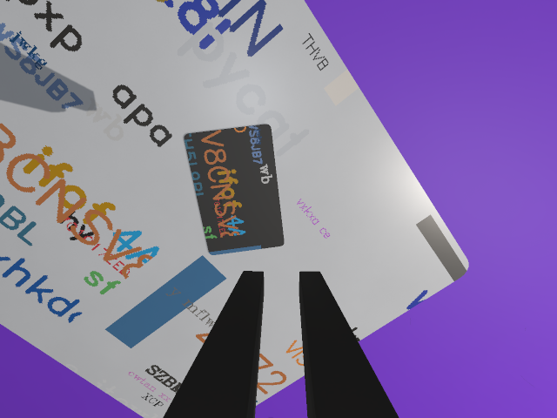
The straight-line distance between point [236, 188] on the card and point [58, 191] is 4.4 in.
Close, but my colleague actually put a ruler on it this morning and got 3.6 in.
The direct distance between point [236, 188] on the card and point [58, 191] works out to 3.6 in.
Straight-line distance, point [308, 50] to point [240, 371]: 5.7 in.
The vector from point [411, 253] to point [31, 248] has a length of 8.6 in.
